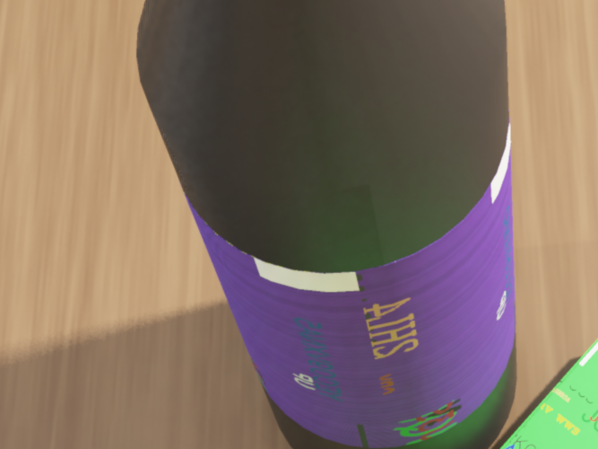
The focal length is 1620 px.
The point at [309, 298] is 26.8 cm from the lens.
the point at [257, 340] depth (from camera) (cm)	30.2
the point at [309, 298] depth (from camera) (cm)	26.8
